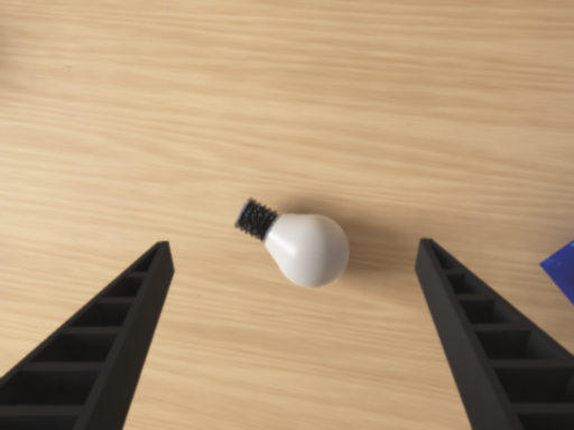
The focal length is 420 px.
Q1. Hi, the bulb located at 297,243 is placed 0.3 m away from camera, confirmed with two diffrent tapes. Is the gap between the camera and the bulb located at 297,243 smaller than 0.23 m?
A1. No

